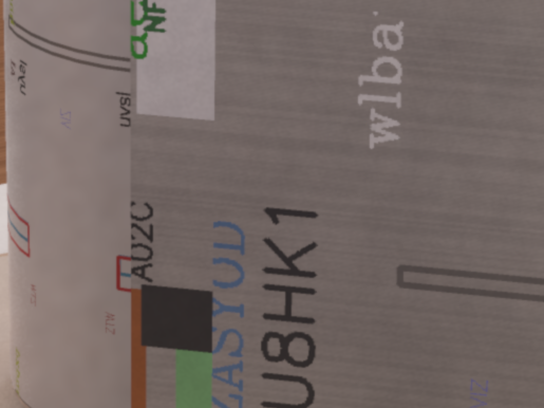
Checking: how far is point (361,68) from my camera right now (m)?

about 0.504 metres

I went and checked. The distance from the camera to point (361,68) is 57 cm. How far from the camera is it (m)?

0.57 metres

